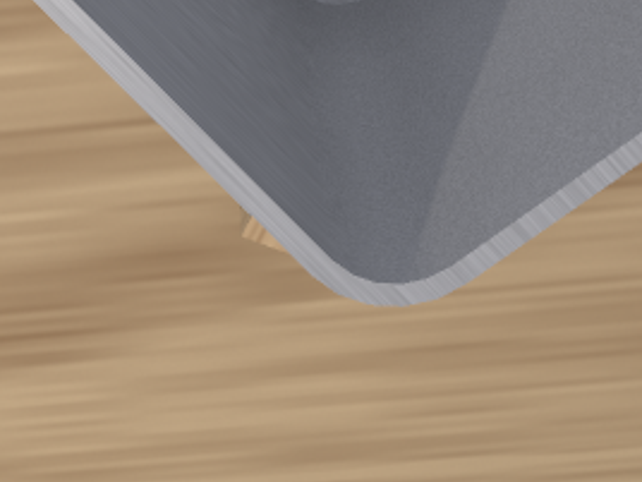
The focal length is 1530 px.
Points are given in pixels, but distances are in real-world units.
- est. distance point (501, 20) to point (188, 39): 0.047m
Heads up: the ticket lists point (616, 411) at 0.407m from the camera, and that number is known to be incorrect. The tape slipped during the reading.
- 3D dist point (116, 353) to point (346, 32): 0.078m
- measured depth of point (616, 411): 0.285m
